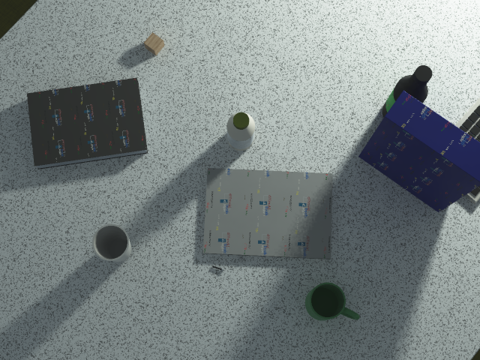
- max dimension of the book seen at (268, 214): 0.24 metres
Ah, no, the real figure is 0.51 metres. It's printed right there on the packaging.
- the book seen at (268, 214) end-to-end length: 0.51 metres
